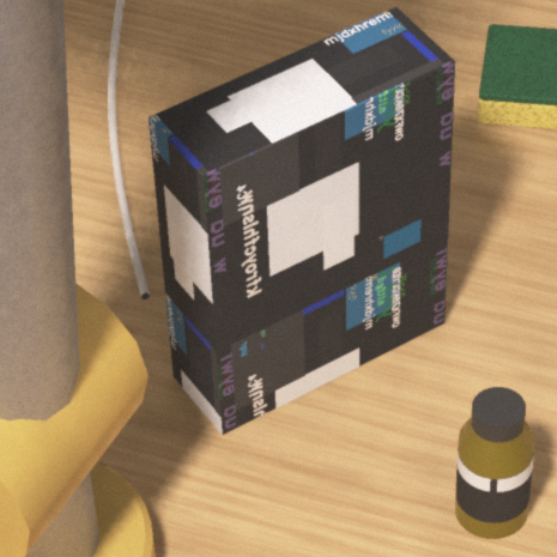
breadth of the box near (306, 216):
0.18 meters
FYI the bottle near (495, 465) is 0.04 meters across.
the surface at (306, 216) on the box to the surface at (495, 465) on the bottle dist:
0.17 meters
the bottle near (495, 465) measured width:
0.04 meters
